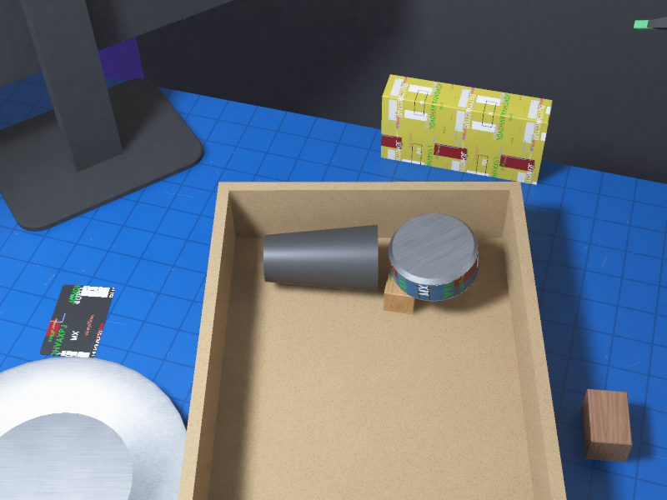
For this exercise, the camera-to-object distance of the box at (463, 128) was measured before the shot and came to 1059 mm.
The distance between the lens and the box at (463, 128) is 1059 mm.
